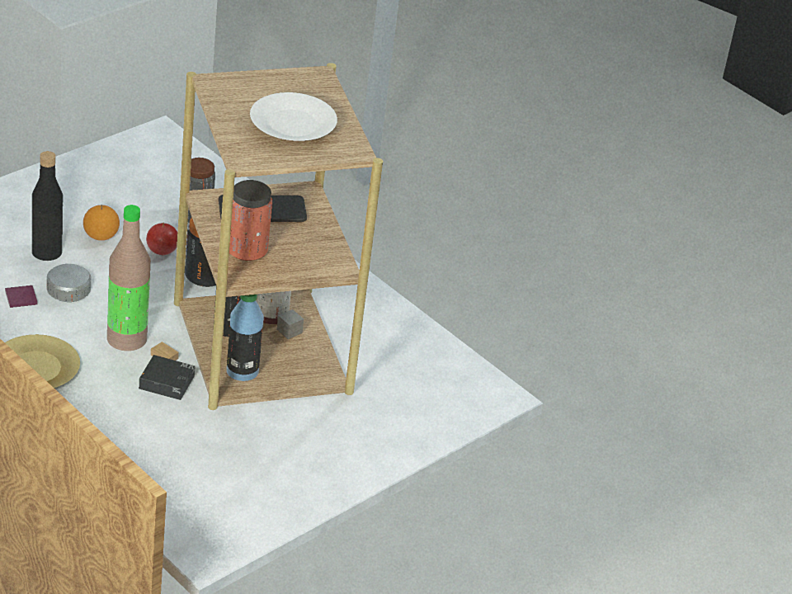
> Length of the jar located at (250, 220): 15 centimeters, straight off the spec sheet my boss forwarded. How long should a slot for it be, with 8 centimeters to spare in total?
23 centimeters.
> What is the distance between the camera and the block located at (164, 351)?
405 centimeters.
